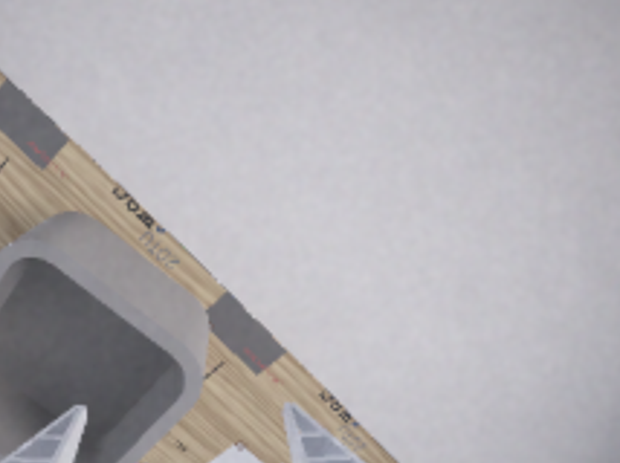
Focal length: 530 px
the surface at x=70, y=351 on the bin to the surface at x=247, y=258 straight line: 106 mm
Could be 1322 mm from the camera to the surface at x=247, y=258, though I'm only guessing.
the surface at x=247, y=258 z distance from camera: 258 mm
